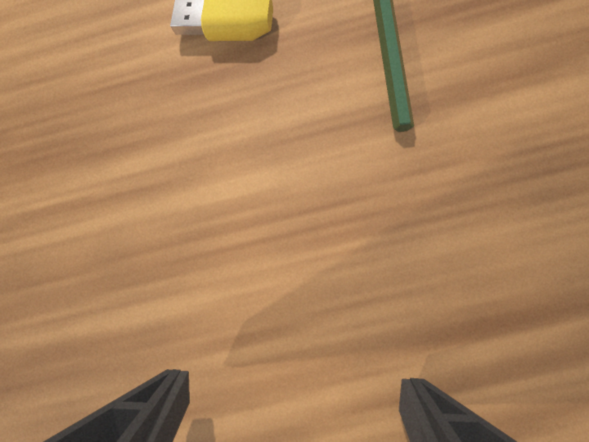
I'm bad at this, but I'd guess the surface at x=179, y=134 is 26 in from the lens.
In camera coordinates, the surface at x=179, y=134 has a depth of 5 in.
